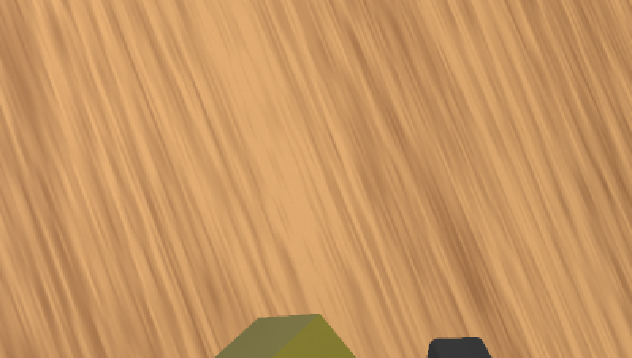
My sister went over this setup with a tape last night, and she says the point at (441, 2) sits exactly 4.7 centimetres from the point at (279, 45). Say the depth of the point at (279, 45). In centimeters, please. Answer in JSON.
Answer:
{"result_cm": 17.5}
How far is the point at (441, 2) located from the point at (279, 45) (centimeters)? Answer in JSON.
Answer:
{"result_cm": 4.7}
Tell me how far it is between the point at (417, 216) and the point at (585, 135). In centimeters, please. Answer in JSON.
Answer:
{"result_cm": 5.5}
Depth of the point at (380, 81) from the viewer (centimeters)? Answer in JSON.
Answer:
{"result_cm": 18.3}
